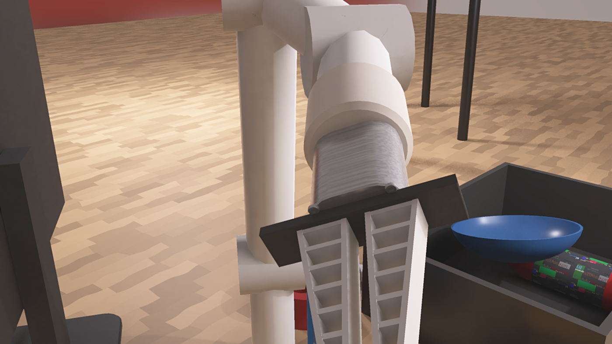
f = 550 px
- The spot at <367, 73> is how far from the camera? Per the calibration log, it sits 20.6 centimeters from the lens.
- 20.6 centimeters
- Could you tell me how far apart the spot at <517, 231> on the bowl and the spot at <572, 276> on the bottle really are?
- ~7.7 centimeters
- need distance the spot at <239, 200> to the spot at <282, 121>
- ~52.1 centimeters
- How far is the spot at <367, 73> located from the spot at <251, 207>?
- ~17.5 centimeters
